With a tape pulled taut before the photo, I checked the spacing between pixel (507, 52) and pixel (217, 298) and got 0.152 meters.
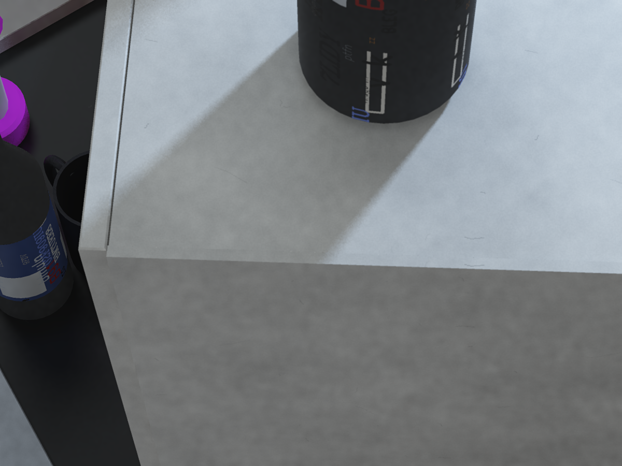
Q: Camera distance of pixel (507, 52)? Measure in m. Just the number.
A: 0.7
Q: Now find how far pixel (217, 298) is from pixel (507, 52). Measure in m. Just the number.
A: 0.152
